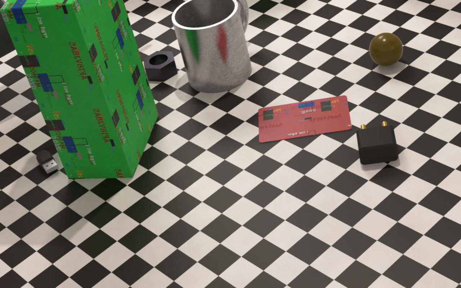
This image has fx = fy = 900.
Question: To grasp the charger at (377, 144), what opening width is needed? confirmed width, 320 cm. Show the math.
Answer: 320 cm can't be right, so I'll go by the picture.
Distance ≈ 76.4 cm
Opposite edges: (358, 145), (395, 140)
Size in pixels = √((395 − 358)² + (145 − 140)²) = 37 px
Physical size = distance × size in pixels / focal length = 76.4 × 37 / 900 = 3.1 cm
